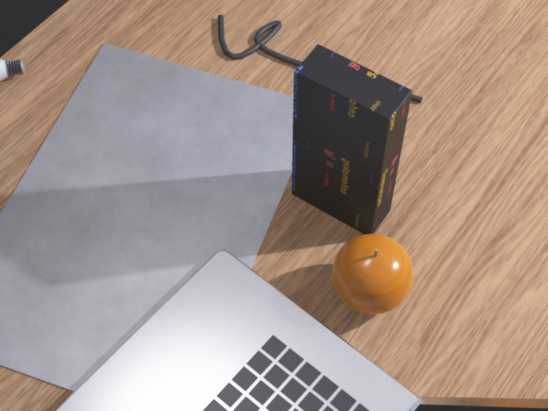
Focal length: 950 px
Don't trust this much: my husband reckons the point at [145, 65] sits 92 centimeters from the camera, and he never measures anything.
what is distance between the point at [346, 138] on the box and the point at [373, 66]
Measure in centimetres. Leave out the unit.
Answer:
23.5
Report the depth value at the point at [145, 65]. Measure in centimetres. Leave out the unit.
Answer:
100.5
